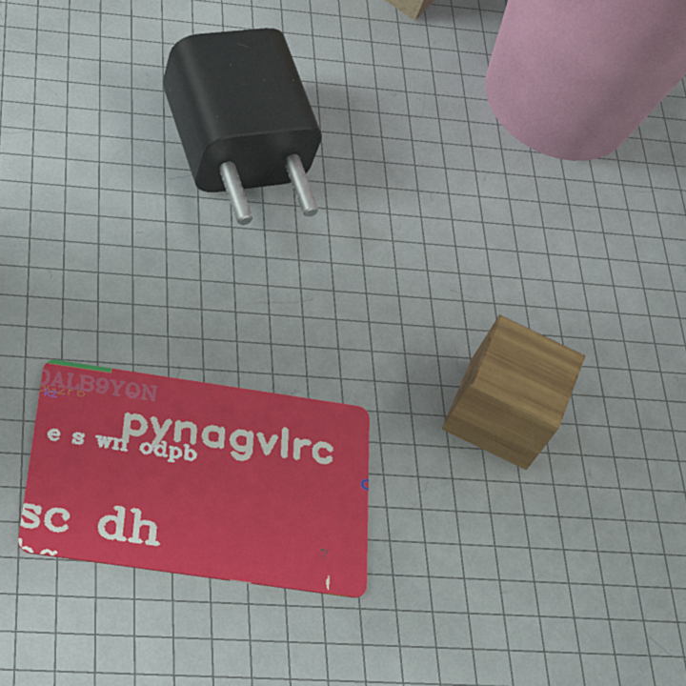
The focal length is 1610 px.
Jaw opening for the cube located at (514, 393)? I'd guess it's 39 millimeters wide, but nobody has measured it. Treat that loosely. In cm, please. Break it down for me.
Depth ≈ 40.5 cm
Edges: (467, 370), (562, 415)
Apparent size = √((562 - 467)² + (415 - 370)²) = 105 px
True size = depth · apparent size / focal length = 40.5 · 105 / 1610 = 2.6 cm
